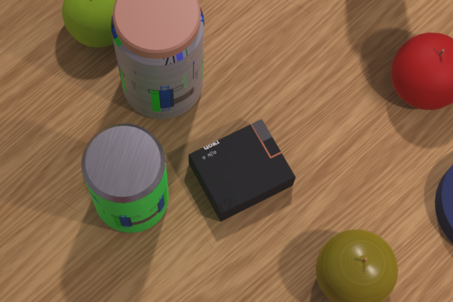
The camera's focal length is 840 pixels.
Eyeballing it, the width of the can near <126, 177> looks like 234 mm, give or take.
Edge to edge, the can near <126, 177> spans 70 mm.
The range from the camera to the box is 816 mm.
